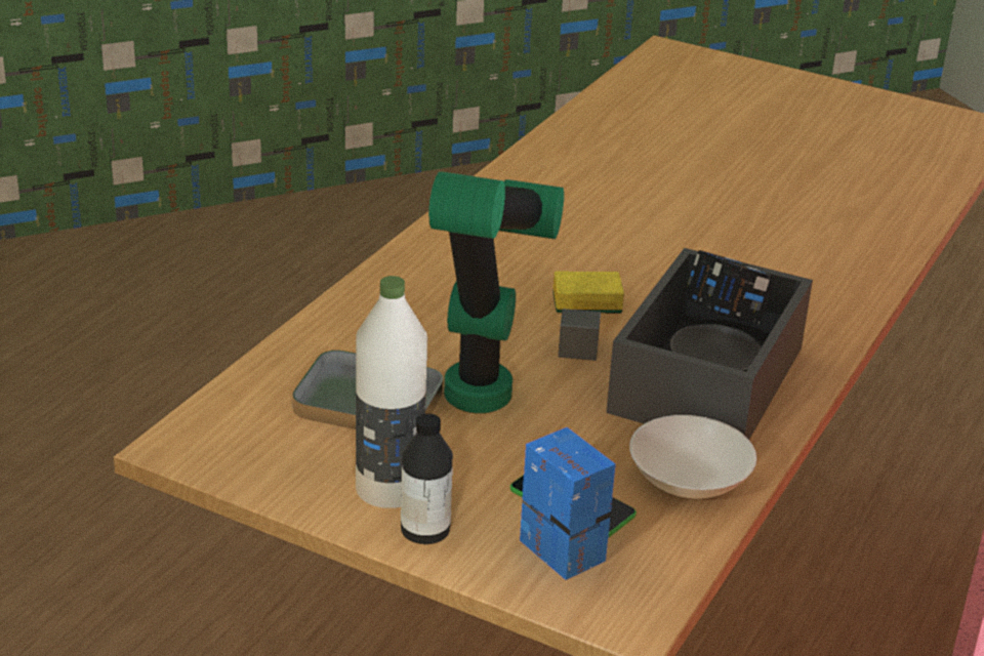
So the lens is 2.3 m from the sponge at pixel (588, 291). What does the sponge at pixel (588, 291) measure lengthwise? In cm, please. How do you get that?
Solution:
Distance ≈ 230.0 cm (as stated)
Edges: (552, 292), (623, 292)
Size in the image = 623 - 552 = 71 px
Focal length ≈ 1680 px
Actual size = distance × size in the image / focal length = 230.0 × 71 / 1680 = 9.7 cm
